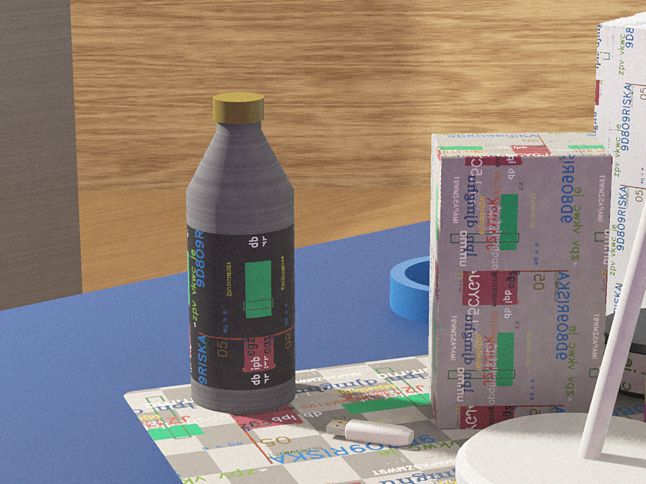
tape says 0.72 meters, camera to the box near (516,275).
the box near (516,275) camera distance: 0.72 meters
